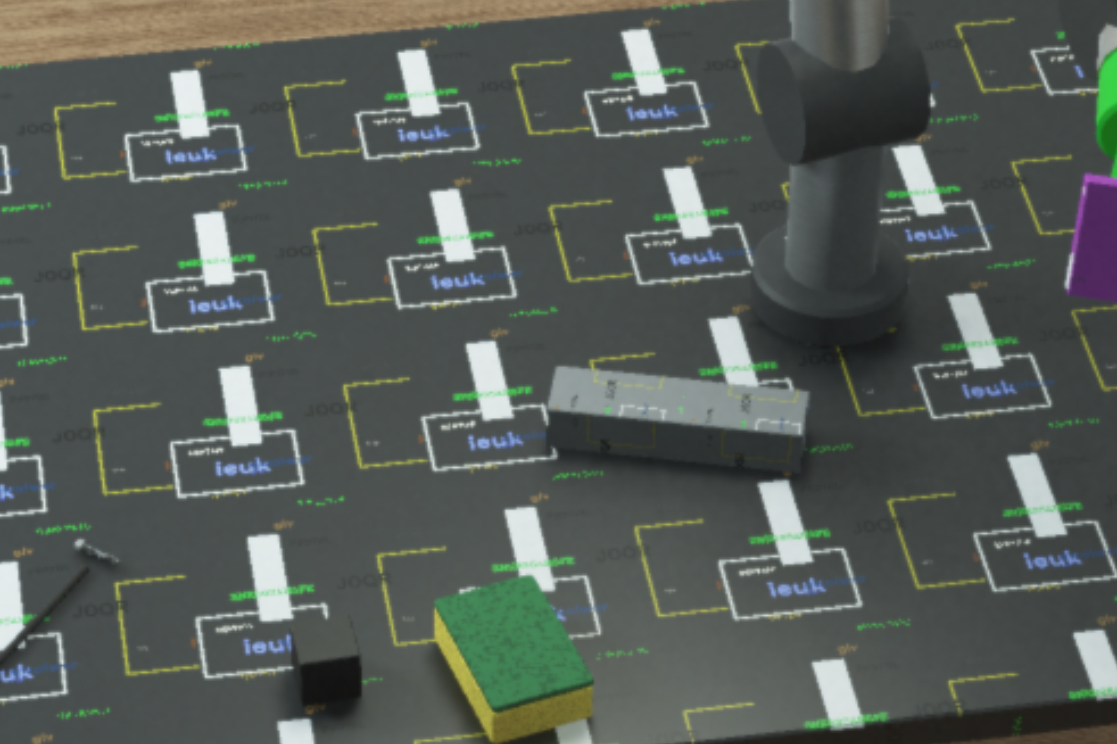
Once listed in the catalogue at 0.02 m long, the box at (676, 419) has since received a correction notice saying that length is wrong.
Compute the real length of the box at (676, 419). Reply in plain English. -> The longest visible dimension of the box at (676, 419) is 0.18 m.
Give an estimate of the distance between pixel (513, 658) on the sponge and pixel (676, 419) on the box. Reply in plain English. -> The direct distance between pixel (513, 658) on the sponge and pixel (676, 419) on the box works out to 0.26 m.
